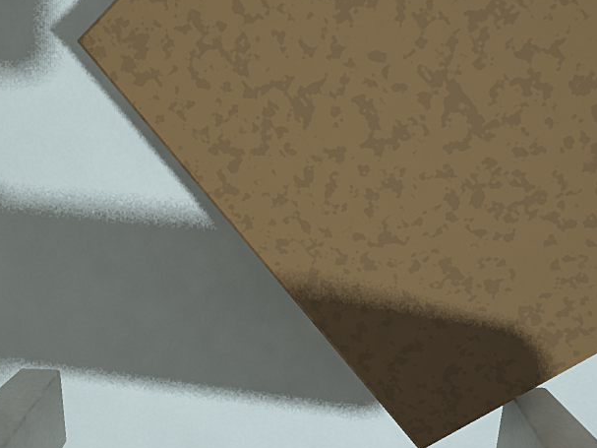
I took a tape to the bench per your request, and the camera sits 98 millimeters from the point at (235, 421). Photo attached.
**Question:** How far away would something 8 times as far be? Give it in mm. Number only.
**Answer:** 784

